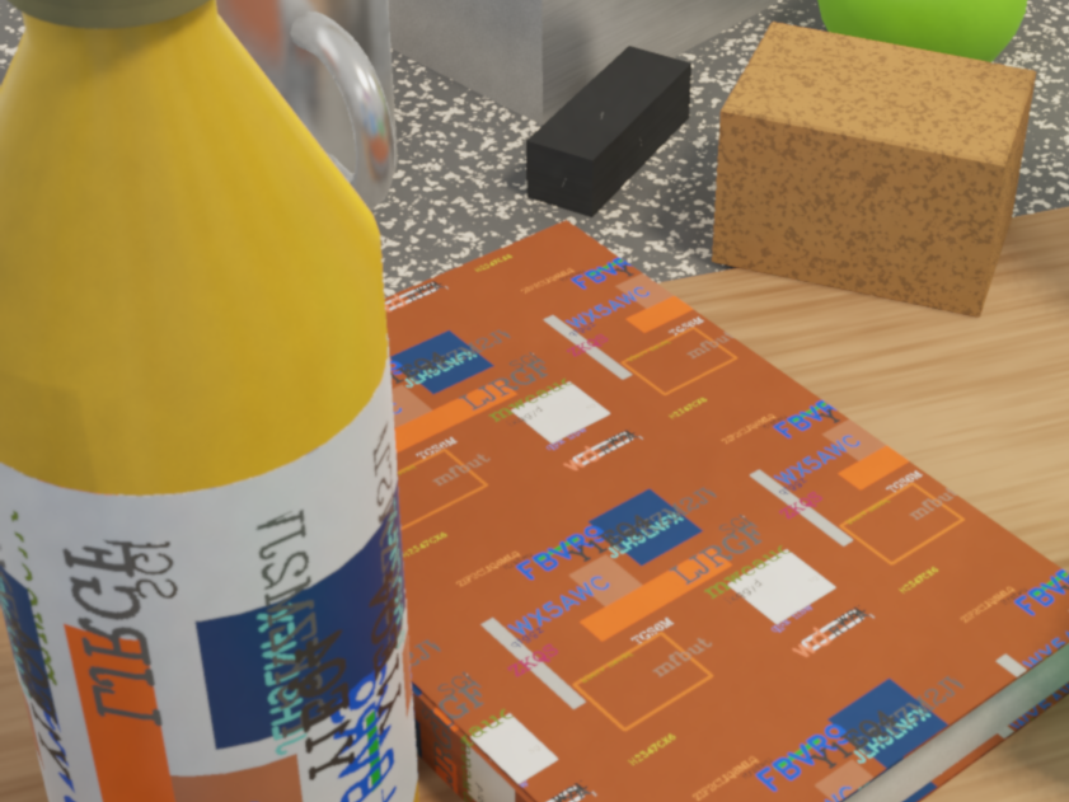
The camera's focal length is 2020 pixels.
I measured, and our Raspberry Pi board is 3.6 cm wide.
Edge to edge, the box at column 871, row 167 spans 8 cm.
